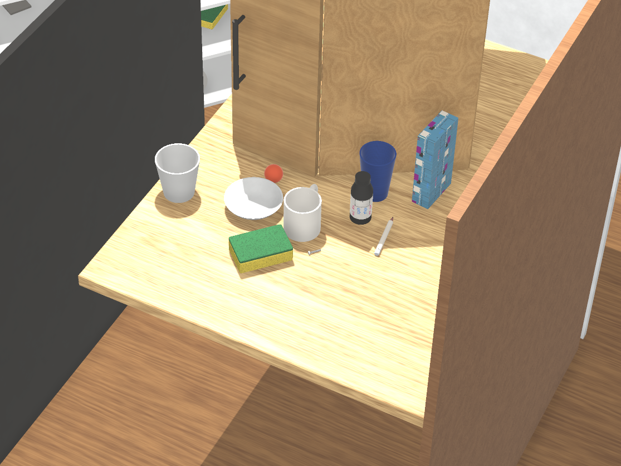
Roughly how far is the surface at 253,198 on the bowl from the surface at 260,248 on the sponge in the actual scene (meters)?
0.17
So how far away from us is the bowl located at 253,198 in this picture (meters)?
3.26
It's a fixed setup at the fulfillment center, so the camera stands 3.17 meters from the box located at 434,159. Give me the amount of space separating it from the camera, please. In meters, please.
3.17
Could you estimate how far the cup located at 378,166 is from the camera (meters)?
3.19
